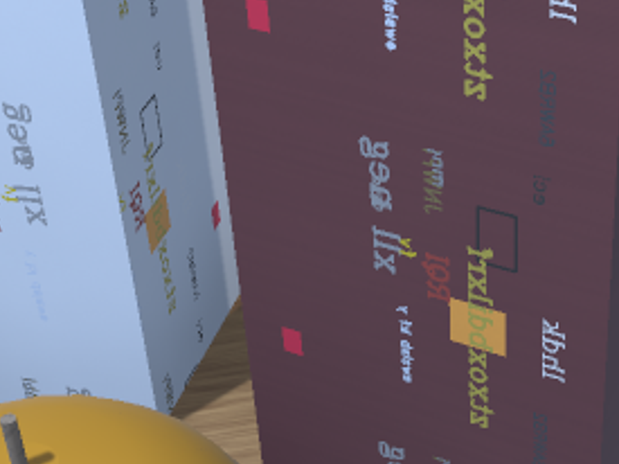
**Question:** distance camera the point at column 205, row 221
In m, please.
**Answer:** 0.376

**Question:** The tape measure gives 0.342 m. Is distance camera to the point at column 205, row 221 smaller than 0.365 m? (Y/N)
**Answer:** Y

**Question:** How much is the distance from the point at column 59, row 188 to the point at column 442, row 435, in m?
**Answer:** 0.11

